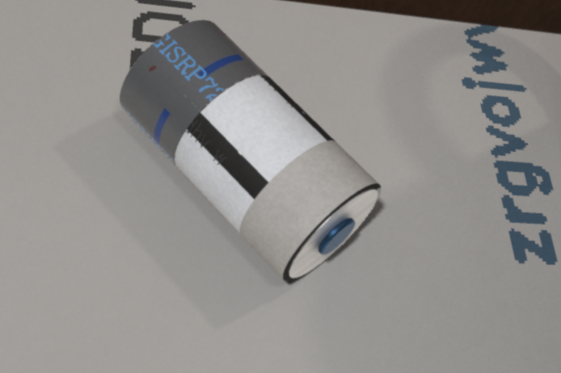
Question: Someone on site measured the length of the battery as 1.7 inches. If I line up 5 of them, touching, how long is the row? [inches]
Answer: 8.5 inches

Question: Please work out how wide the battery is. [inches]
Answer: 0.8 inches

